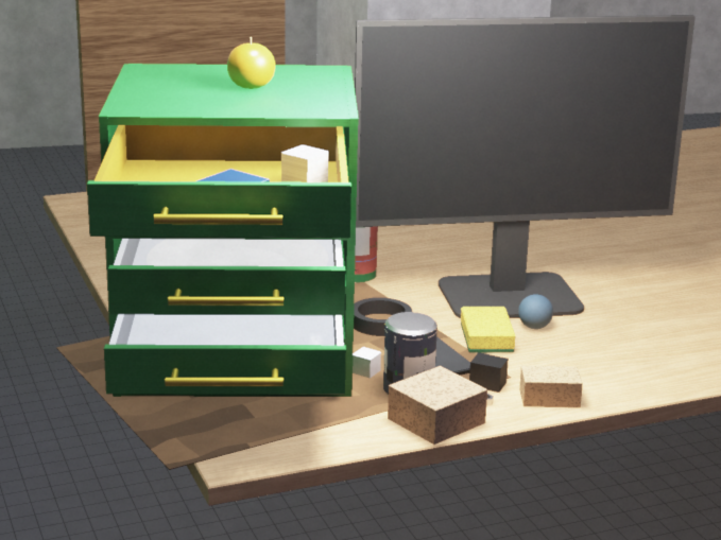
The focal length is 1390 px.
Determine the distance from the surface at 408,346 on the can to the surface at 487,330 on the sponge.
approx. 0.23 m

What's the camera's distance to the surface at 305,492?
approx. 3.08 m

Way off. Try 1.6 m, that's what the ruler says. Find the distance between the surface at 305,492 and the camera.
1.6 m

